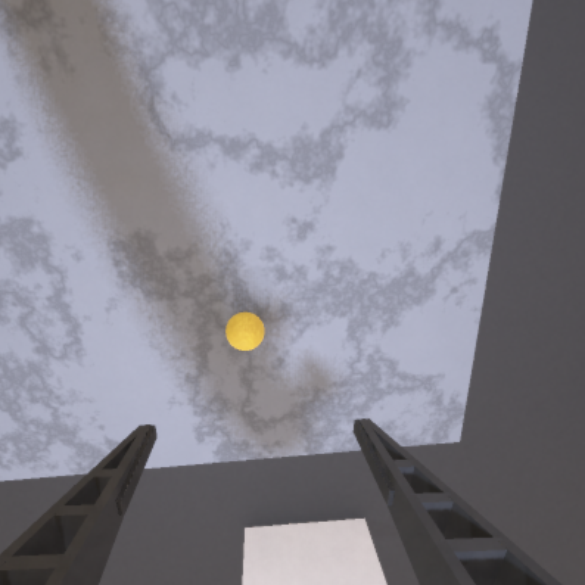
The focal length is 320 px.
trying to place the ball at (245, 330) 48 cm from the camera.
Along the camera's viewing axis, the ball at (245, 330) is 32 cm out.
